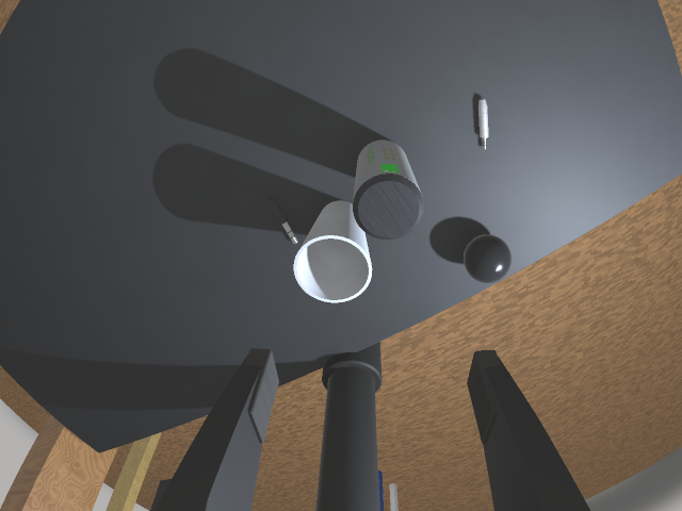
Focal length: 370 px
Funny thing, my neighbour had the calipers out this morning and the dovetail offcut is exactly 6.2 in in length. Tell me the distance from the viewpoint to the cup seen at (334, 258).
15.4 in
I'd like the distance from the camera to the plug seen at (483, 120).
13.4 in
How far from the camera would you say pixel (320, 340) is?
20 in
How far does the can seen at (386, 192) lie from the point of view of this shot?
10.1 in
